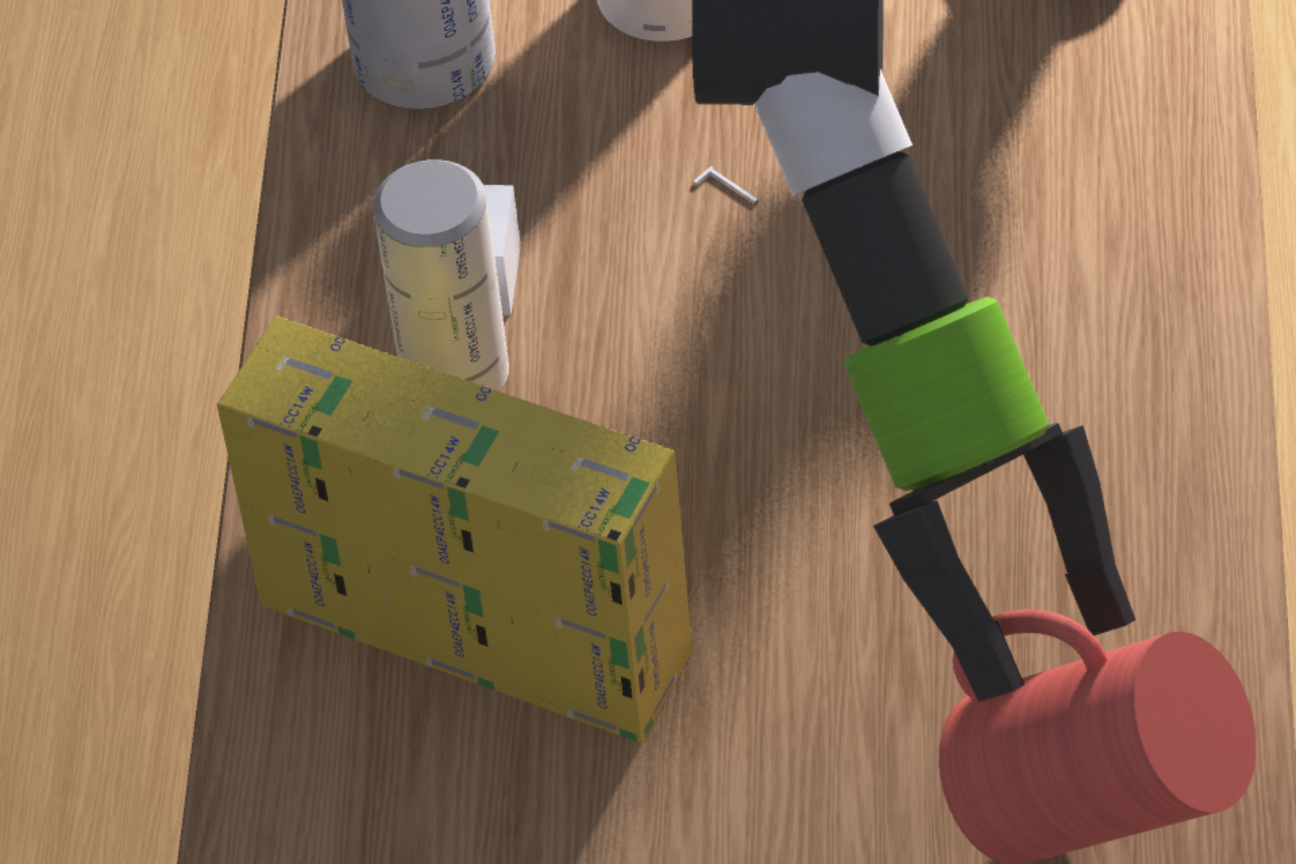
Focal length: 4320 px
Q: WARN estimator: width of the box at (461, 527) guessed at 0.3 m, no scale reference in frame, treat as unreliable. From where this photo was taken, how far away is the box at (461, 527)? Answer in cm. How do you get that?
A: Real size ≈ 22.3 cm
Edge pixels: (224, 440), (687, 608)
Size in pixels = √((687 - 224)² + (608 - 440)²) = 493 px
Distance = focal length · real size / size in pixels = 4320 · 22.3 / 493 = 195.4 cm
